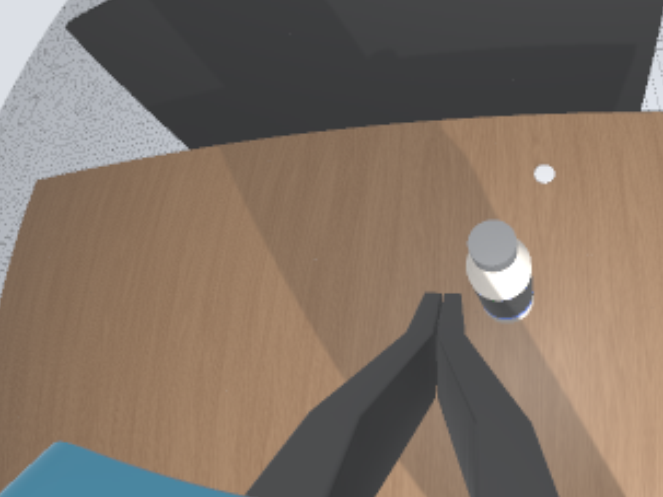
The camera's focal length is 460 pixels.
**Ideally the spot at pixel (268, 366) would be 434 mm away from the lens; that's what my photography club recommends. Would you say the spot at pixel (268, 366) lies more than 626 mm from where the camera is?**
No

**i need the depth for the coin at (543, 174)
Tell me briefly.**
Roughly 397 mm from the viewpoint.

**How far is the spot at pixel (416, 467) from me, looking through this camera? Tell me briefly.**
357 mm.

